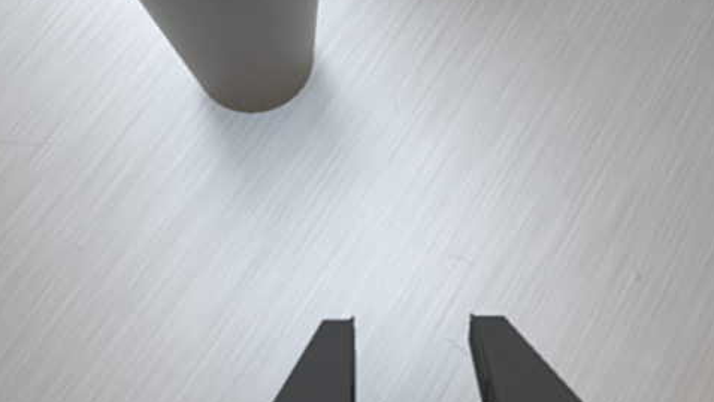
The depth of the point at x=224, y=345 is 23.1 cm.
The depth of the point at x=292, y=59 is 23 cm.
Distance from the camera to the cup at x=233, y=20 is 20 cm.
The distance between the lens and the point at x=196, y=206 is 26.5 cm.
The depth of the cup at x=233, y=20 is 20 cm.
